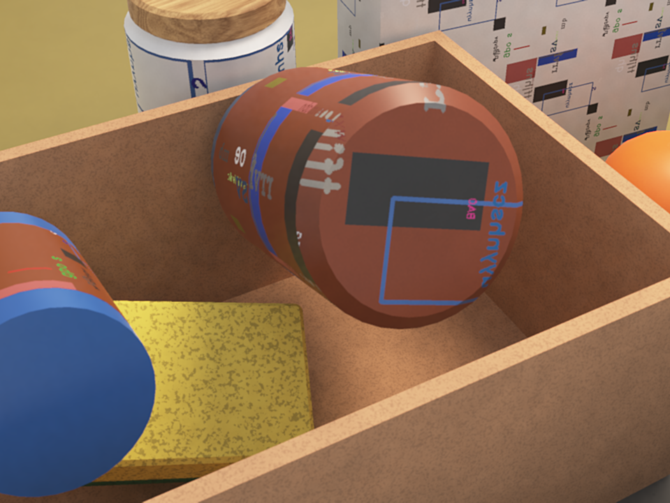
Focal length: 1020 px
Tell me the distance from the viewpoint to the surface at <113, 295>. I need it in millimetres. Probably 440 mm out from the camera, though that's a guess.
488 mm

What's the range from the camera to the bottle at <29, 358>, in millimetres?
301 mm

